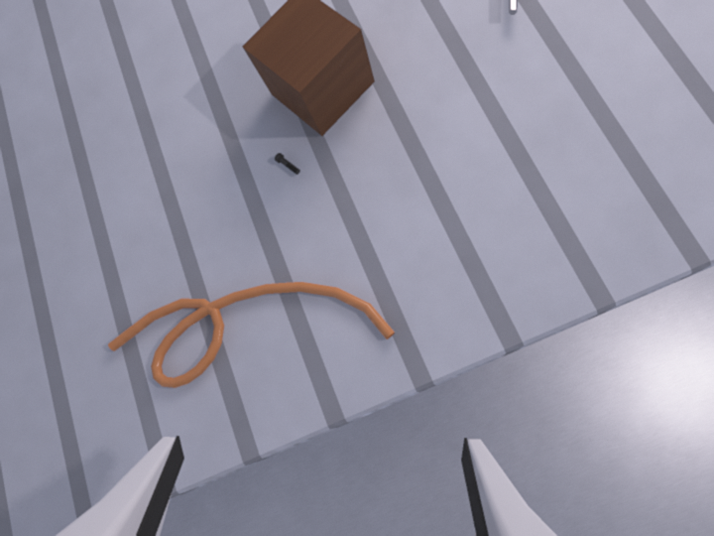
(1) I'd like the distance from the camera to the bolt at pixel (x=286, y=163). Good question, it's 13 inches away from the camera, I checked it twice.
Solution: 13 inches
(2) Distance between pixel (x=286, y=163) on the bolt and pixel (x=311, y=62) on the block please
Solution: 2.6 inches
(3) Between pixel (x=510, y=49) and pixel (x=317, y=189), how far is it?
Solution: 6 inches
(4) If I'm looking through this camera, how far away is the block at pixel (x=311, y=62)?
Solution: 11.5 inches
